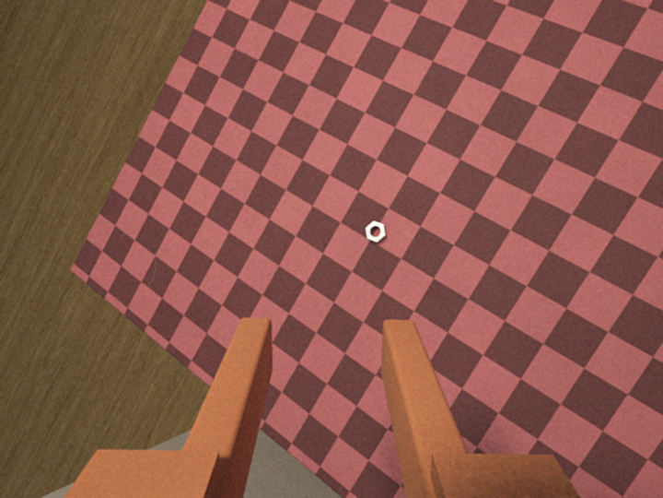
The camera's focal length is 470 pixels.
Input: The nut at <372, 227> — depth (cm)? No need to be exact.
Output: 34
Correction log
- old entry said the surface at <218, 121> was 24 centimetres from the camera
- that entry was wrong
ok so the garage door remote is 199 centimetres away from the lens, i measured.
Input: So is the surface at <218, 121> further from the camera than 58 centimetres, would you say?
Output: No
